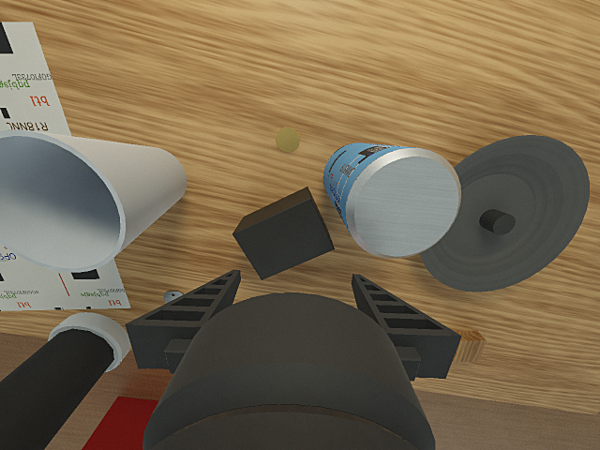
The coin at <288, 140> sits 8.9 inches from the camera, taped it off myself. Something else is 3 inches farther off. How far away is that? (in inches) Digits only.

11.9

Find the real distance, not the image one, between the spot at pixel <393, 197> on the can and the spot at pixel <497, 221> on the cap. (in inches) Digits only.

7.6

